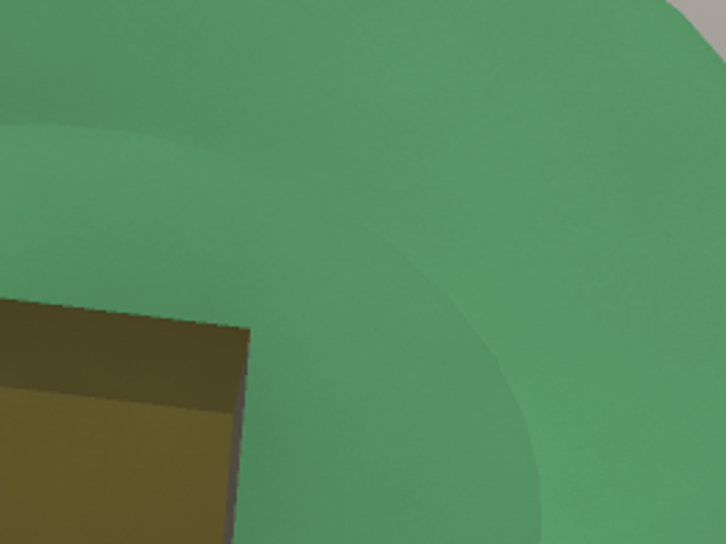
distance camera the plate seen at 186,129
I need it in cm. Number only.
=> 18.8
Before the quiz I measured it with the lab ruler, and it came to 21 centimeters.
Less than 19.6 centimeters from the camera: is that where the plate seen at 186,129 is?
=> no
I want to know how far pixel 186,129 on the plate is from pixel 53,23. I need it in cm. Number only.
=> 2.5
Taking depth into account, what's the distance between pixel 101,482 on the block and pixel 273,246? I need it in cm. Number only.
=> 4.6
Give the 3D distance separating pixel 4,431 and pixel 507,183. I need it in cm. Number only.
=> 8.5
